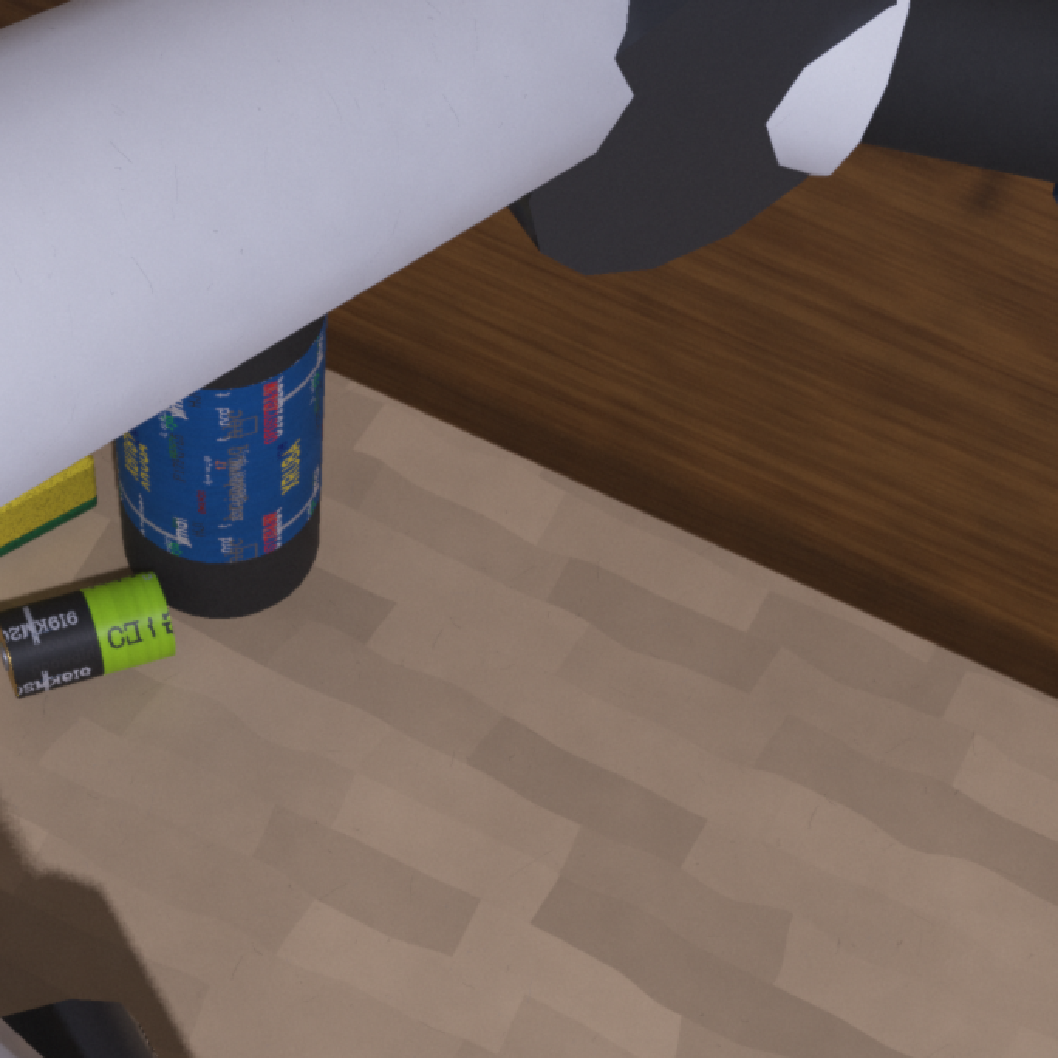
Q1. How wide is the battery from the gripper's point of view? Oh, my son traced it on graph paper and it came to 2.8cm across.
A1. 2.8cm

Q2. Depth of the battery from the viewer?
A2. 93.6cm

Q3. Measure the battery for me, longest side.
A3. 5.4cm

